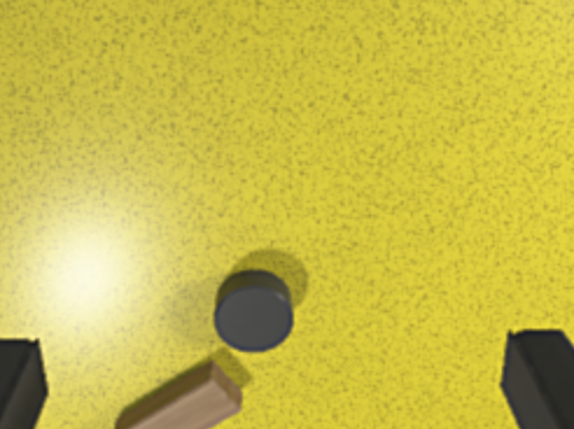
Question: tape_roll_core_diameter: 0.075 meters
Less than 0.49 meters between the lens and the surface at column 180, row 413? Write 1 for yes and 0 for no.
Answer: 1

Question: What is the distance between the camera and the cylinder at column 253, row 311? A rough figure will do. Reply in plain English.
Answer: About 0.39 meters from the camera.

